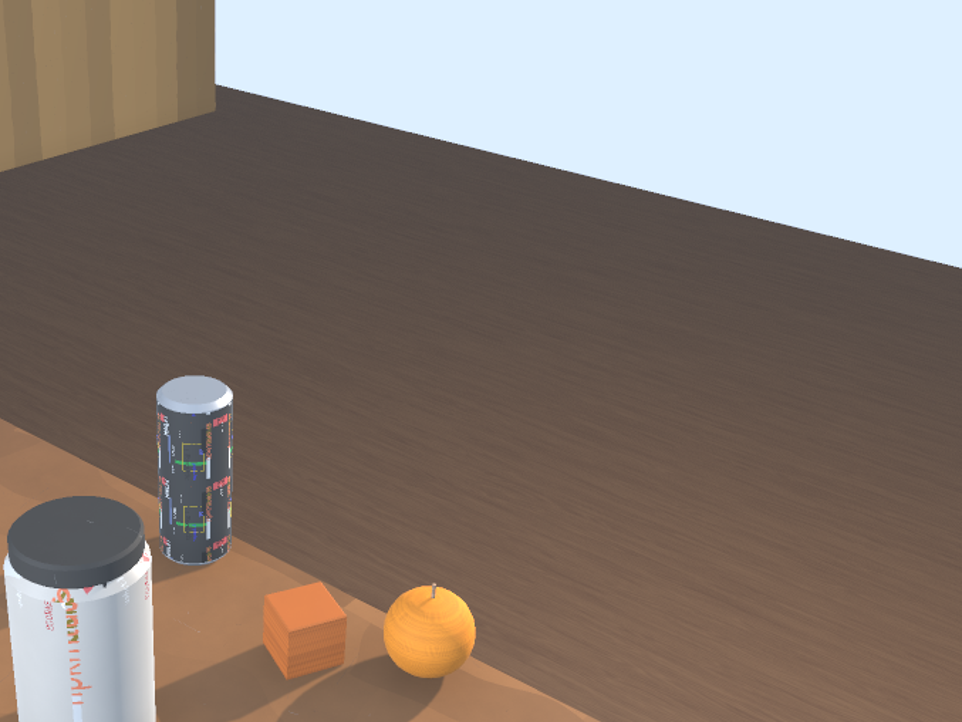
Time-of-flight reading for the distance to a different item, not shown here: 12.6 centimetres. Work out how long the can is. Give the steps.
Depth ≈ 82.8 cm
Opposite edges: (194, 375), (194, 564)
Apparent span = 564 - 375 = 189 px
Focal length ≈ 1150 px
True span = depth * apparent span / focal length = 82.8 * 189 / 1150 = 13.6 cm
